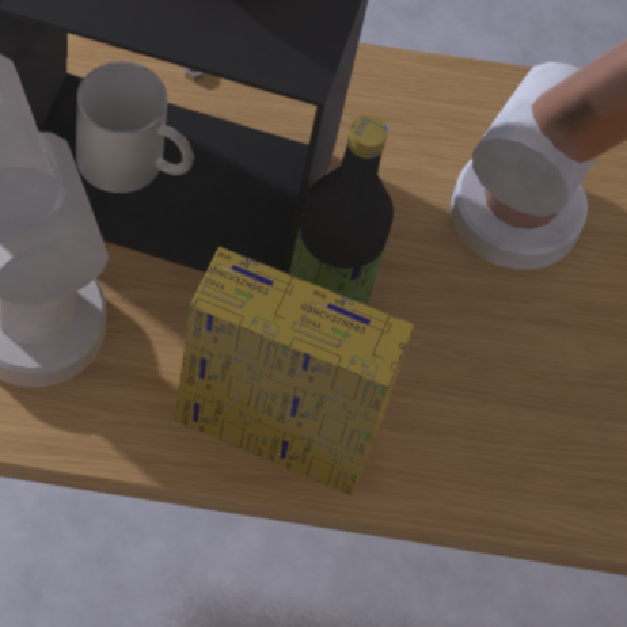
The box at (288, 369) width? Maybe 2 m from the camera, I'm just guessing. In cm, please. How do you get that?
Depth ≈ 146.7 cm
Edges: (186, 331), (384, 410)
Apparent size = √((384 - 186)² + (410 - 331)²) = 213 px
Focal length ≈ 1800 px
True size = depth · apparent size / focal length = 146.7 · 213 / 1800 = 17.4 cm
